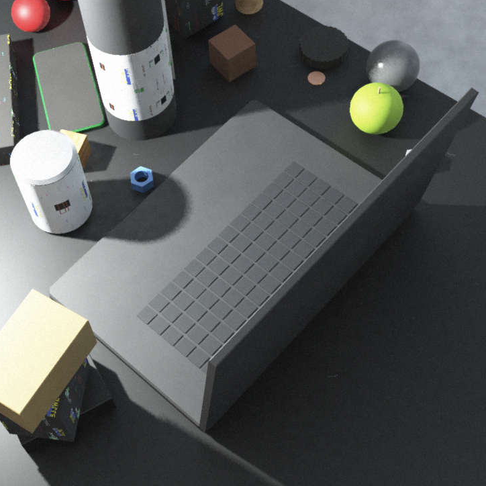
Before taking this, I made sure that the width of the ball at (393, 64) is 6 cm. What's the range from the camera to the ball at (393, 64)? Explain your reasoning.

Real size = 6.0 cm (as stated)
Opposite edges: (369, 56), (418, 72)
Size in pixels = √((418 - 369)² + (72 - 56)²) = 52 px
Focal length ≈ 910 px
Depth = focal length · real size / size in pixels = 910 · 6.0 / 52 = 105.0 cm
